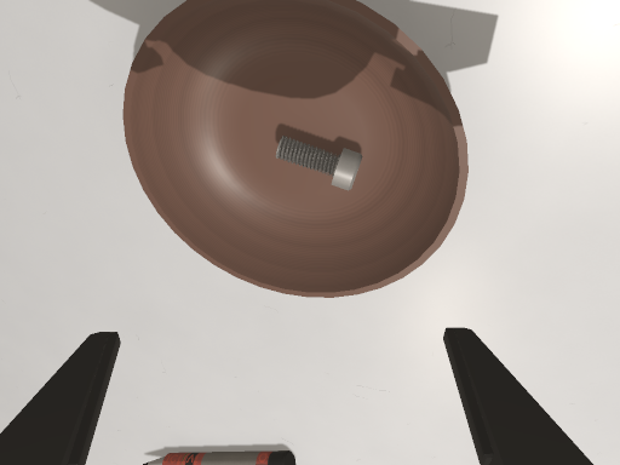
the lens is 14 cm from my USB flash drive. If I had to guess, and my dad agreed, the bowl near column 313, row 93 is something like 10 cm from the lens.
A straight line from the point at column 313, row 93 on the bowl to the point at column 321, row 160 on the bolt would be 2.6 cm long.
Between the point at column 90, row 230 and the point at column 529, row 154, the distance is 22.3 cm.
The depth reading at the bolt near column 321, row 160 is 21.2 cm.
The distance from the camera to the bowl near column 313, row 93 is 20.8 cm.
